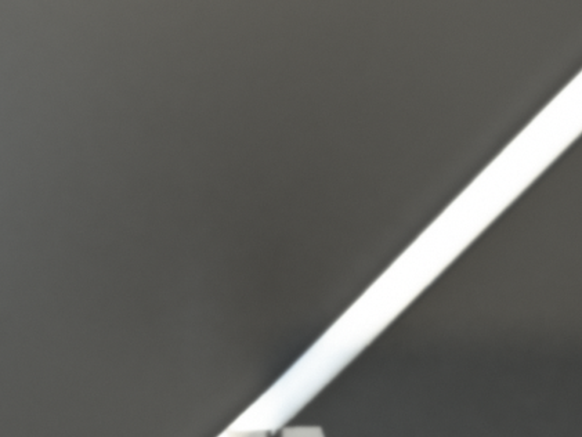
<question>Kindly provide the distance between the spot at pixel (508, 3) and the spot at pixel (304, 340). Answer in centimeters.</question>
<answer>7.1</answer>
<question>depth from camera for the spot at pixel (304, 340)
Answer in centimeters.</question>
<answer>12.8</answer>
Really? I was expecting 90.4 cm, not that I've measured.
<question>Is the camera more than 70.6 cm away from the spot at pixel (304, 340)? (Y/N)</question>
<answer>N</answer>
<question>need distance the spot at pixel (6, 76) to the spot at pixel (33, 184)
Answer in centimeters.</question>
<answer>1.9</answer>
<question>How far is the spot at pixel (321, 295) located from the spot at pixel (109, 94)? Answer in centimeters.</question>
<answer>5.3</answer>
